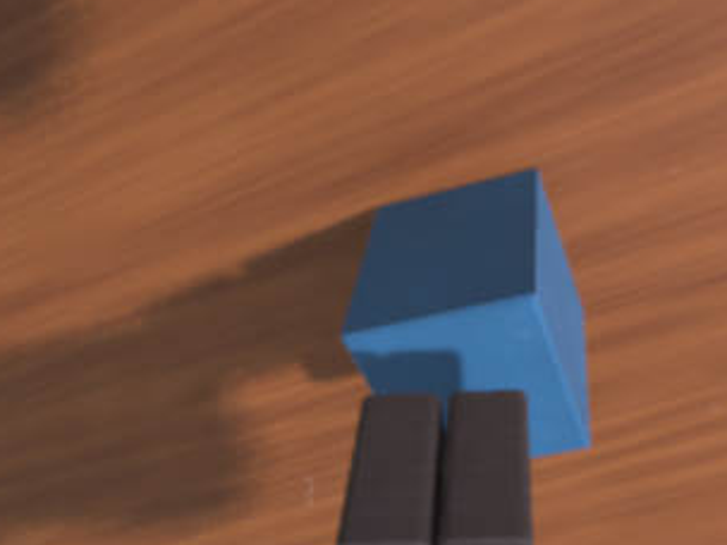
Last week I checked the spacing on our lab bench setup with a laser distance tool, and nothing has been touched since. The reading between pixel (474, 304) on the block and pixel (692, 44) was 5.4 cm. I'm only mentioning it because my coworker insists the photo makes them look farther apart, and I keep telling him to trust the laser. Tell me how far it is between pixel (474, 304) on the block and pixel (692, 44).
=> 5.4 cm.
